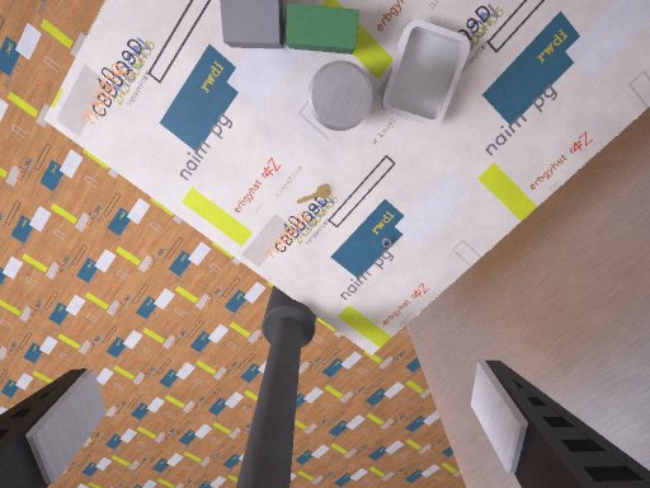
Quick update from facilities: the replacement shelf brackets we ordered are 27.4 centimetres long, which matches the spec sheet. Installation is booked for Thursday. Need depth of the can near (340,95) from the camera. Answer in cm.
34.1 centimetres
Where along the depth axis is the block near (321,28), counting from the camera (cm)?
38.8 centimetres
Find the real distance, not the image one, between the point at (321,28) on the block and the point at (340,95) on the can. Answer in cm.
11 centimetres
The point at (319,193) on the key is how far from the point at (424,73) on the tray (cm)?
21 centimetres
